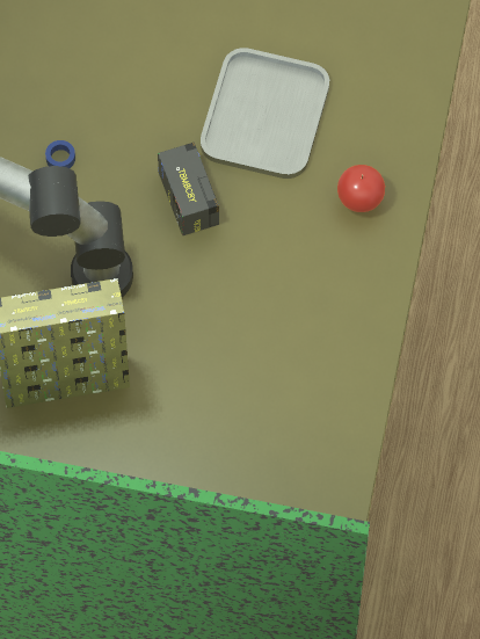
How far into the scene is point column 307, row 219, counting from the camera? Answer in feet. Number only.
16
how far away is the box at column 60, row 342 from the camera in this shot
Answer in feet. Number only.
15
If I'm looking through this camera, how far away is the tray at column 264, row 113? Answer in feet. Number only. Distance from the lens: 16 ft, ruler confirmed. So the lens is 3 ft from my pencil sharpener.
16
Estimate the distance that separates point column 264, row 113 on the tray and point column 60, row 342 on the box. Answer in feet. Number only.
2
